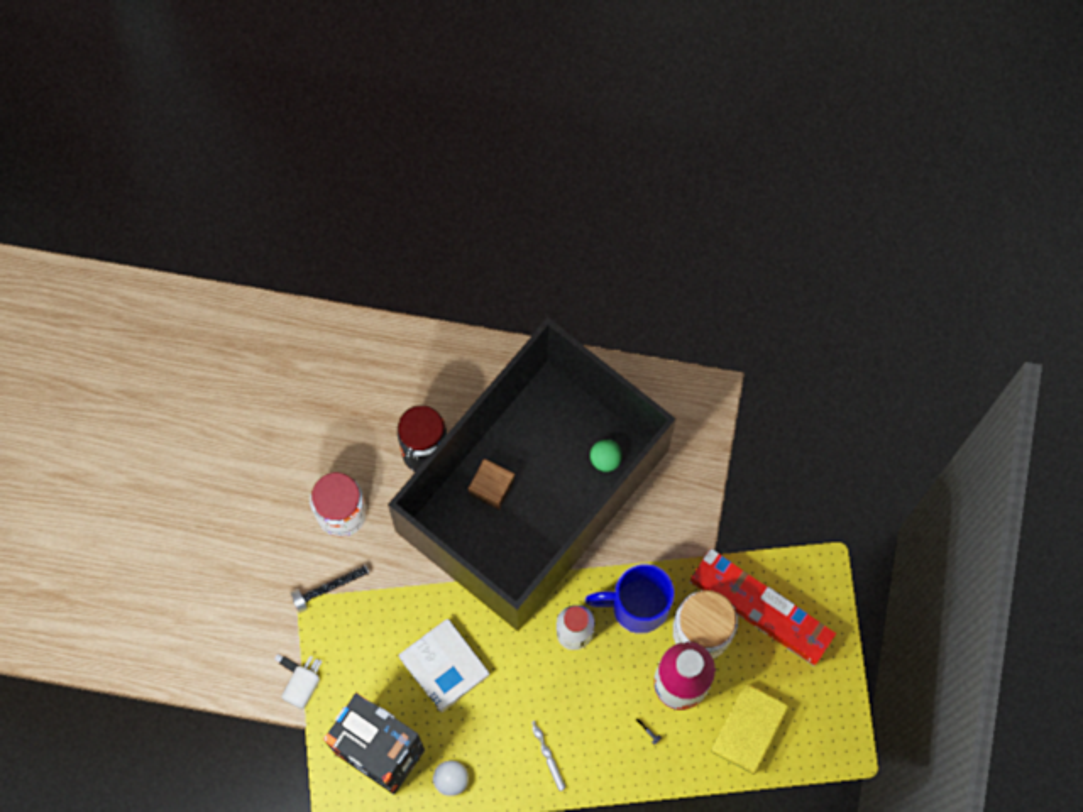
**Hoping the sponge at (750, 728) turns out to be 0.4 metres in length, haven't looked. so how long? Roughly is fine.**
roughly 0.1 metres

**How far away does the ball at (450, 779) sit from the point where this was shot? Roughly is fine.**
roughly 2.8 metres

